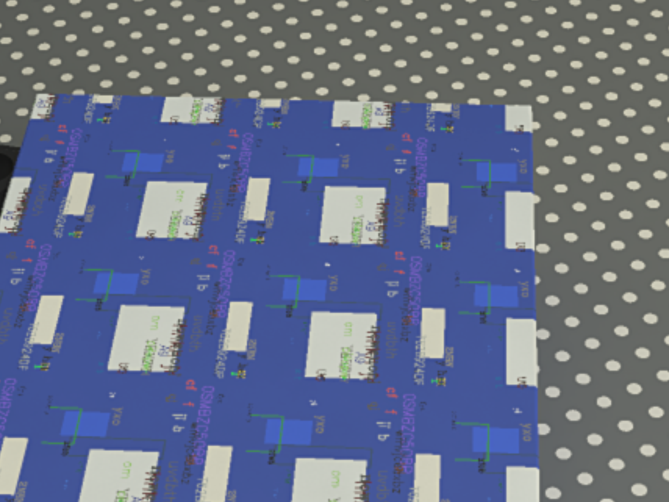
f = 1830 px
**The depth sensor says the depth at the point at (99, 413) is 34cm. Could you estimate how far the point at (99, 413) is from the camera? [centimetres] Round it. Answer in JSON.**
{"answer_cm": 34}

